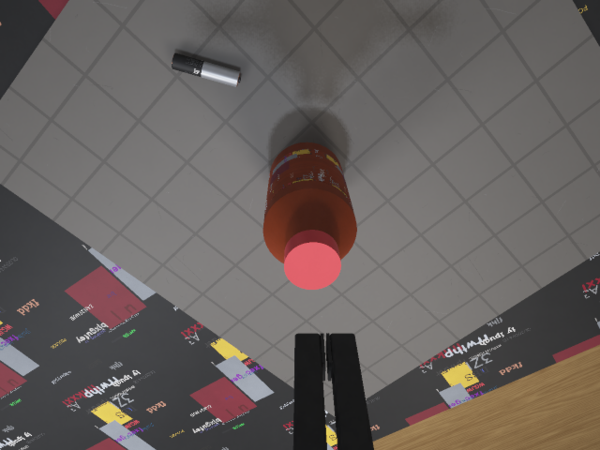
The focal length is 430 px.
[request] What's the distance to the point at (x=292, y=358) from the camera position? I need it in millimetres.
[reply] About 425 millimetres
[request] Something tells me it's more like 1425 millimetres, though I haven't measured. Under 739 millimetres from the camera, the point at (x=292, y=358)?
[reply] Yes
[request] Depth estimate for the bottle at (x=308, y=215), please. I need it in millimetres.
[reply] About 236 millimetres
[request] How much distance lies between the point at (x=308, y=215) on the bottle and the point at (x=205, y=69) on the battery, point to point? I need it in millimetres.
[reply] About 127 millimetres
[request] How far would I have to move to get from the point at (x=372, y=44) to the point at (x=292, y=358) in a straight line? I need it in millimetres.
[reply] About 293 millimetres
